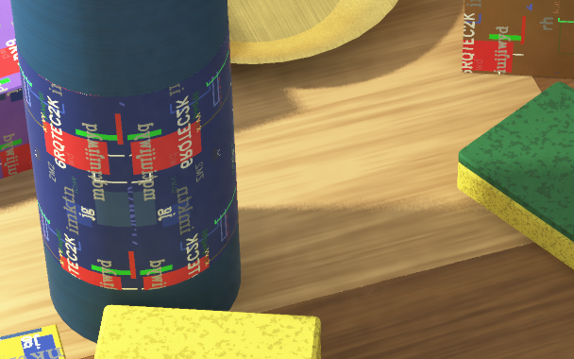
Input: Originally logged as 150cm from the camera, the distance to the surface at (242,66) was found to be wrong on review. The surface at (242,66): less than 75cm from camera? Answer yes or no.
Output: no
